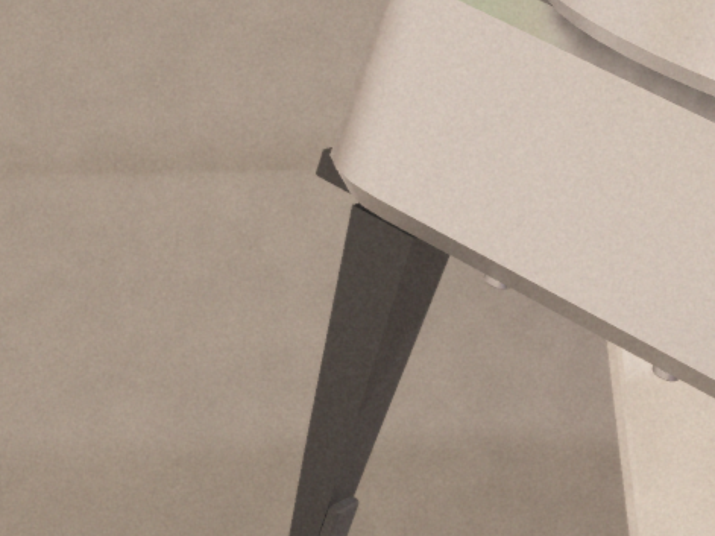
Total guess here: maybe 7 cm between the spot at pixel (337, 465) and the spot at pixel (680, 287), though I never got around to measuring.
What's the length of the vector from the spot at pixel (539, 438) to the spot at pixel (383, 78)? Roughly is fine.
131 cm
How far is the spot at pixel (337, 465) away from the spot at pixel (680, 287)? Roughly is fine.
10 cm
